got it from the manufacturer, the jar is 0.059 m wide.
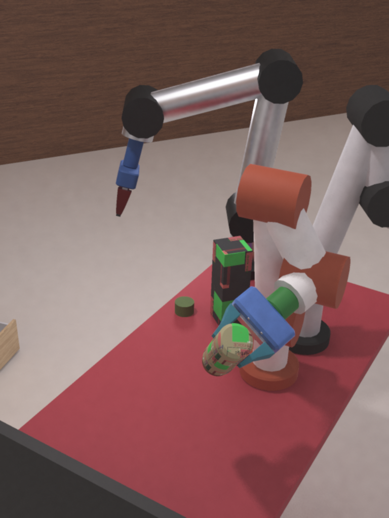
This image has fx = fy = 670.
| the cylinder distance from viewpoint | 1.709 m |
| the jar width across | 0.059 m |
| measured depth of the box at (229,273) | 1.605 m |
